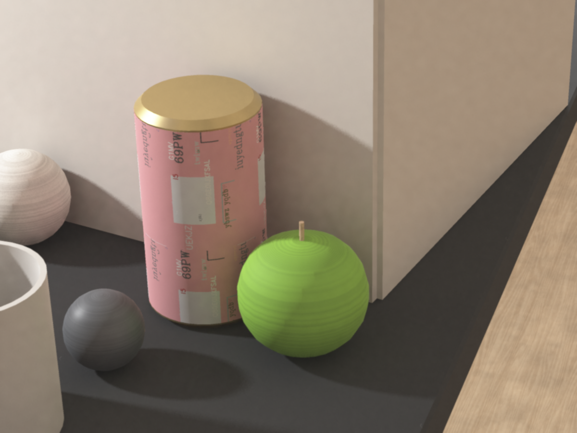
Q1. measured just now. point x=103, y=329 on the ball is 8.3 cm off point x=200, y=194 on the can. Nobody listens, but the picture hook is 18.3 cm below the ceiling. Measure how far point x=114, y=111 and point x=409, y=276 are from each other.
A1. Straight line: 19.1 cm.

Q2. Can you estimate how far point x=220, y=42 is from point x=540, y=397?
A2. Straight line: 131.4 cm.

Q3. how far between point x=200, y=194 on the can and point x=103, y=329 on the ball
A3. It comes to 8.3 cm.

